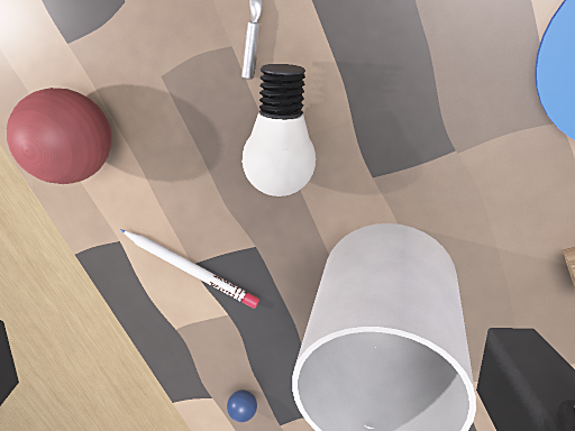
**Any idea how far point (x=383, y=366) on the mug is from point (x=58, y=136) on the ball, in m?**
0.251 metres

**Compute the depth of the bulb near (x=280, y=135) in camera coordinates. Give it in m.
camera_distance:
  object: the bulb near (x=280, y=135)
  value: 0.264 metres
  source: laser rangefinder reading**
0.264 metres

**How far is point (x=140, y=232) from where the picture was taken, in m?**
0.365 metres

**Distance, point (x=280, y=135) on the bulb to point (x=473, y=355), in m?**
0.217 metres

